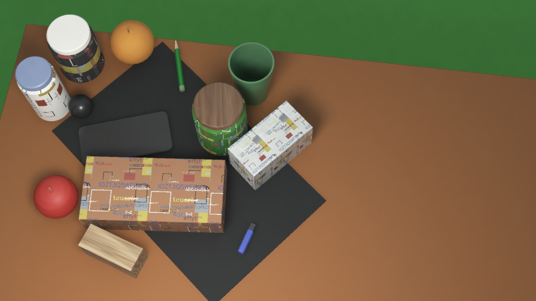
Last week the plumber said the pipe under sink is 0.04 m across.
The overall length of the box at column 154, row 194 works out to 0.23 m.
